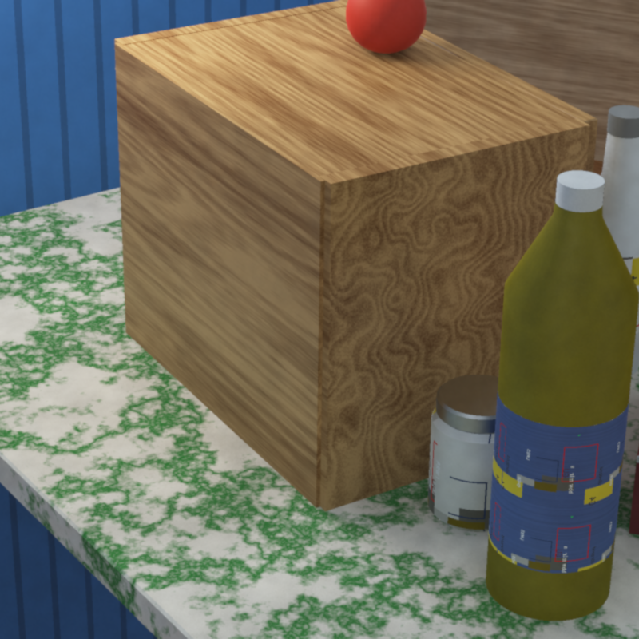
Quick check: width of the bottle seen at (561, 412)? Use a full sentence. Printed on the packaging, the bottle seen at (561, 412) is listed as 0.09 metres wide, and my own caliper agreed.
The bottle seen at (561, 412) measures 0.09 metres across.
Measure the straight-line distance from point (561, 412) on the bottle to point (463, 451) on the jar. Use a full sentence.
Going straight from point (561, 412) on the bottle to point (463, 451) on the jar covers 0.16 metres.
